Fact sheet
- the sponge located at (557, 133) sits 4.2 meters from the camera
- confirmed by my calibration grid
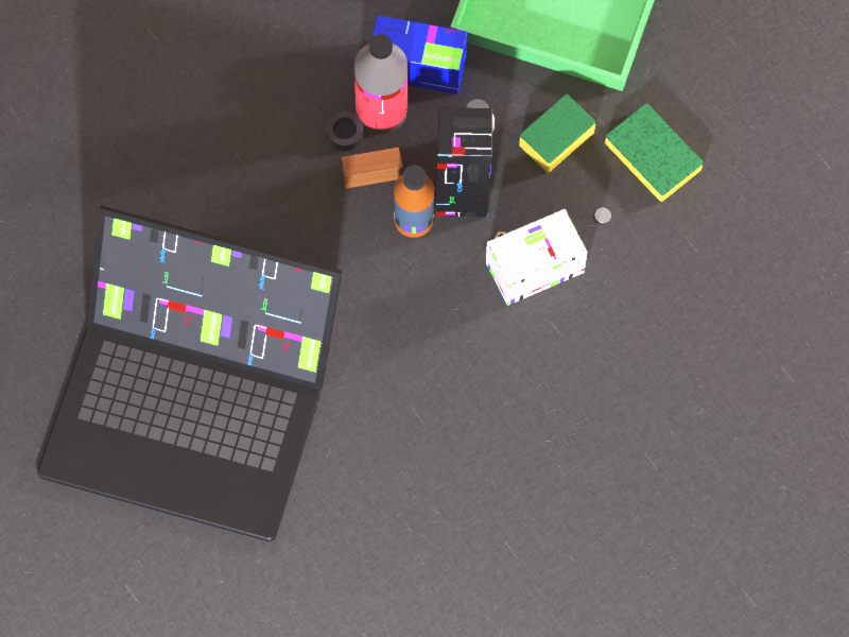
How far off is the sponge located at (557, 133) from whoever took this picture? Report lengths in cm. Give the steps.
Depth ~ 420.0 cm (given)
Answer: 420.0 cm
